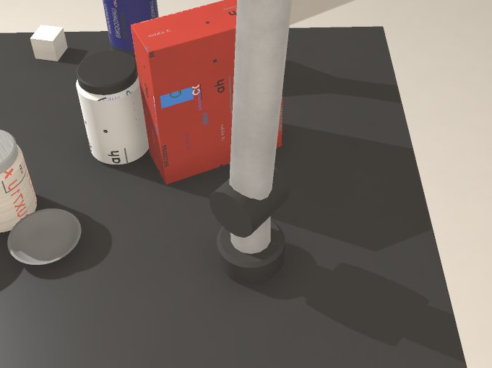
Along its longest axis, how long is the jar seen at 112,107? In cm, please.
14.3 centimeters
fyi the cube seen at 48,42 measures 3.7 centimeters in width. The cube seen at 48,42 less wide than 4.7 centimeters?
yes
